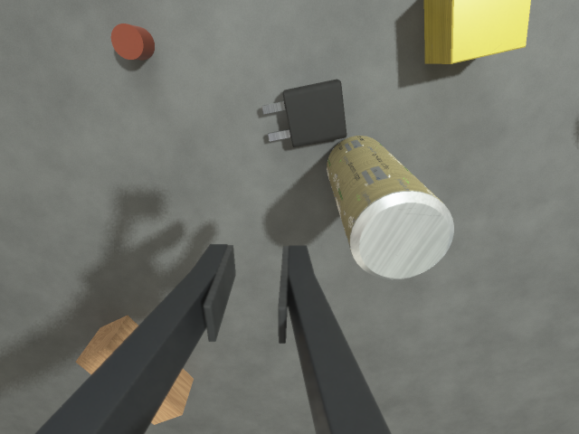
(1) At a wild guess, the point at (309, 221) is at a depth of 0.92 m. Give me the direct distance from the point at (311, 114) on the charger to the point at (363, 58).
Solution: It comes to 0.059 m.
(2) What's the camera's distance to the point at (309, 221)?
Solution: Somewhere near 0.302 m.
